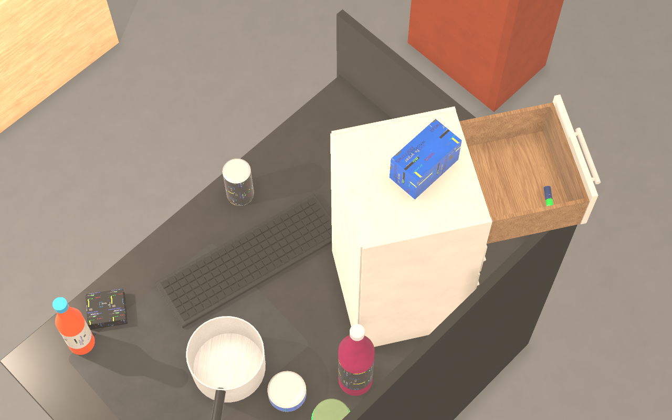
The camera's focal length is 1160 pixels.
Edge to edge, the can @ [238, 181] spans 0.2 ft.
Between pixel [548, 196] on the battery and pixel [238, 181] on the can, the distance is 2.4 ft.
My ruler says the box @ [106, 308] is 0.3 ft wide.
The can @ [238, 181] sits 9.1 ft from the camera.
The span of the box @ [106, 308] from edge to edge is 0.3 ft.
